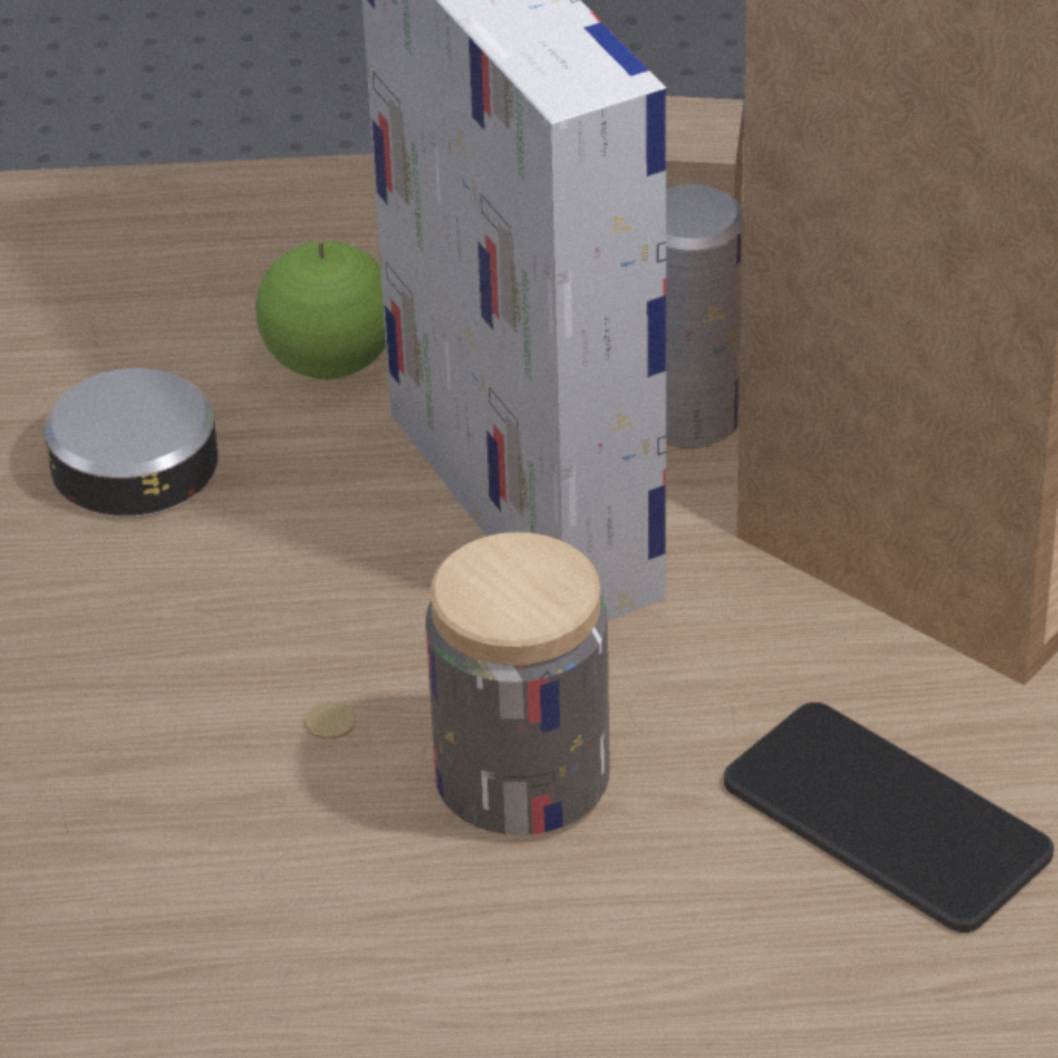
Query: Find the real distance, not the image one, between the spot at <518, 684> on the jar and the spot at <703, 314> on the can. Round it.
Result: About 0.3 m.
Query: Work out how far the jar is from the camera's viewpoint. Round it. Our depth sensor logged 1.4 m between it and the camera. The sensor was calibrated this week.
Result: 1.4 m, going by the figure you gave.
